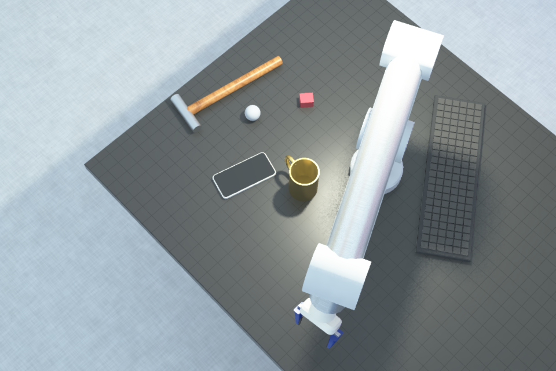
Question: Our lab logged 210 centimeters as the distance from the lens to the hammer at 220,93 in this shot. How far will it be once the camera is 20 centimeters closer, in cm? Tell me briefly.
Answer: Going by the figure you gave, it's 190 centimeters.

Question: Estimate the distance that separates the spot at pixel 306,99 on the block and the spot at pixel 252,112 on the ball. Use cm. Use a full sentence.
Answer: Measured point to point, the spot at pixel 306,99 on the block and the spot at pixel 252,112 on the ball are 14 centimeters apart.

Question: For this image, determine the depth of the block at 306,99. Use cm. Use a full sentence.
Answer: Seen from the camera, the block at 306,99 lies at a depth of 209 centimeters.

